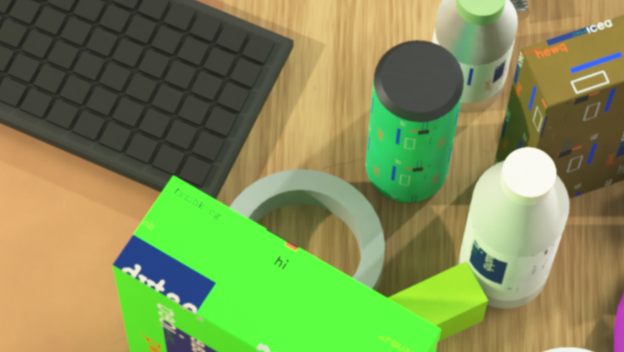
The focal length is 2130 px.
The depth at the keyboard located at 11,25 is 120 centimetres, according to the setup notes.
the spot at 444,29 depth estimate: 113 centimetres
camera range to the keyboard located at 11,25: 120 centimetres
